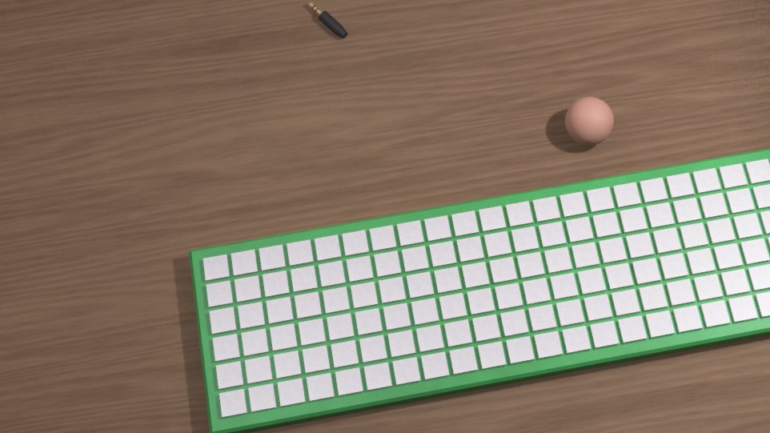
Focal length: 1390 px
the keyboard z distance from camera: 36.8 in
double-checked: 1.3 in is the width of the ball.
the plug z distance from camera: 39.9 in
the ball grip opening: 1.3 in
